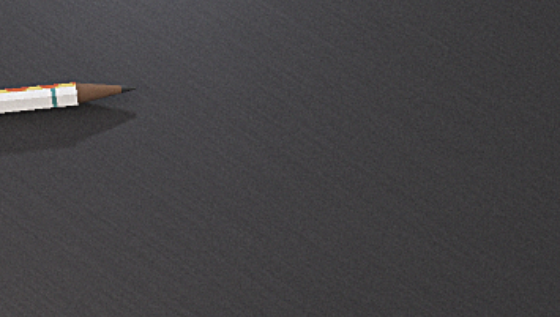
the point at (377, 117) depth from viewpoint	24.2 centimeters
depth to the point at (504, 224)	23.2 centimeters
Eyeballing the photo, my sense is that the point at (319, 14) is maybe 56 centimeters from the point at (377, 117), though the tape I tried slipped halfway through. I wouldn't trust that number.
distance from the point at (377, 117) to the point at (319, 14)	4.2 centimeters
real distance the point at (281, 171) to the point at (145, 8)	7.1 centimeters
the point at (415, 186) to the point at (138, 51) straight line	9.6 centimeters
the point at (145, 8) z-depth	24.5 centimeters
